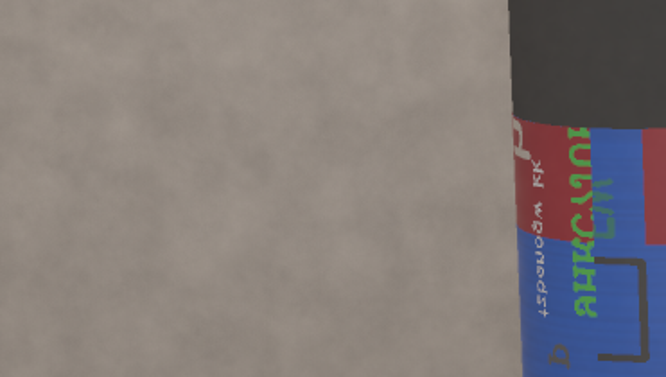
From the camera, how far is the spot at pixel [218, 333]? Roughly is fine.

Approximately 304 cm

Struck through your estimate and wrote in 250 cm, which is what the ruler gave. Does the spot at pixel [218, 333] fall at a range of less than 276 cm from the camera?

Yep

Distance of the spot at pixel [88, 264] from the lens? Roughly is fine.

Approximately 251 cm

